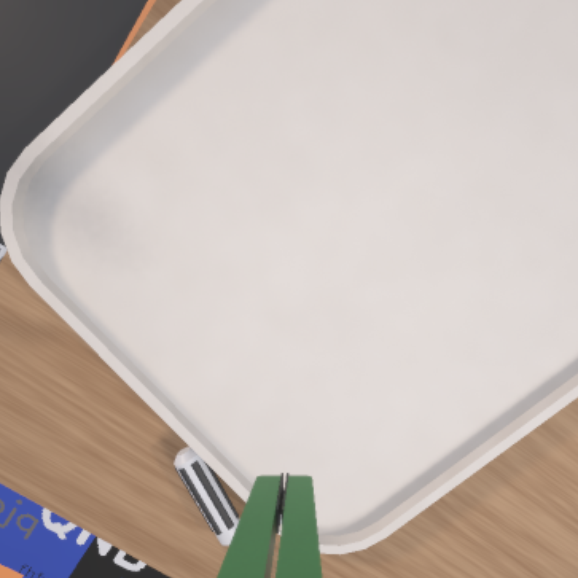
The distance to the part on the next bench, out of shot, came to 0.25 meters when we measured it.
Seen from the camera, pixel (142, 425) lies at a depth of 0.215 meters.
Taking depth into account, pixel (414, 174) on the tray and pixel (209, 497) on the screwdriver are 0.167 meters apart.
